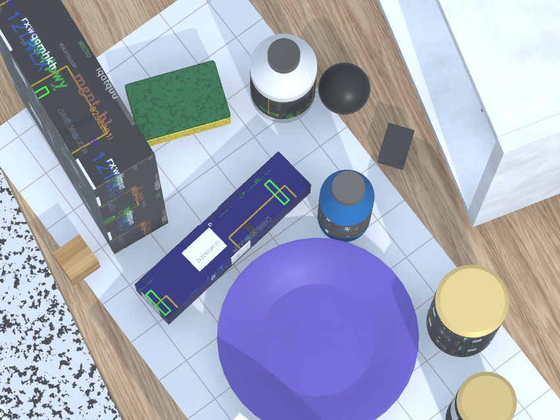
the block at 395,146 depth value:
2.16 m
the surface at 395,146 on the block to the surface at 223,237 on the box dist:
0.19 m
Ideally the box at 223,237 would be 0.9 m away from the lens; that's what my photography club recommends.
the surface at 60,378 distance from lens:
2.78 m
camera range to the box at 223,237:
2.13 m
